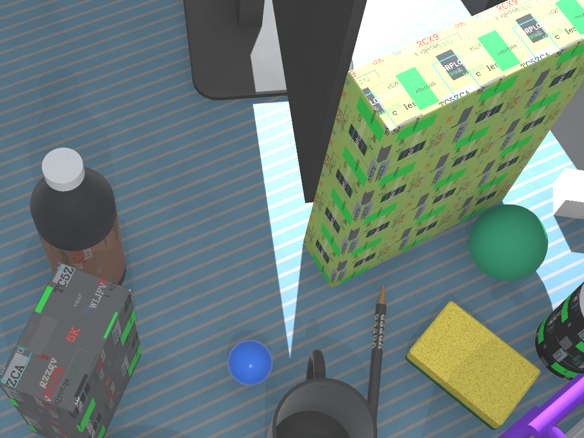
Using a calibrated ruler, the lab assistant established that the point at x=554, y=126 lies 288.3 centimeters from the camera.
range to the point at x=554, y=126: 288.3 centimeters.
